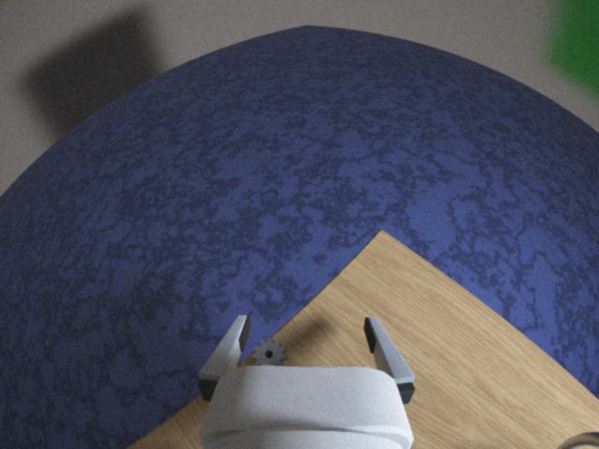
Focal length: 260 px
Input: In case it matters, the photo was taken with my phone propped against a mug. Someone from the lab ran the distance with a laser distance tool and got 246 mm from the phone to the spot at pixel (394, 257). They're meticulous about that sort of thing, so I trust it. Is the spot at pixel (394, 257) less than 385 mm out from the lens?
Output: yes
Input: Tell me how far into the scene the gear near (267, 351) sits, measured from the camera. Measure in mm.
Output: 191
